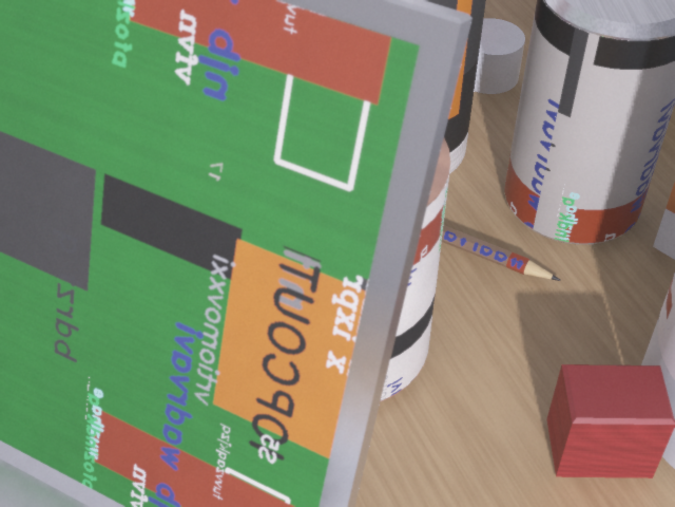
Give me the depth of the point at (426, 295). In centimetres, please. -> 39.2 cm, roughly.
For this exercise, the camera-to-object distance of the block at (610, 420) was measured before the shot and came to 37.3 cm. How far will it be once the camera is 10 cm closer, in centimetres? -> That comes to 27.3 cm.
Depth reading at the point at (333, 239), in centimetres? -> That's 28.5 cm.
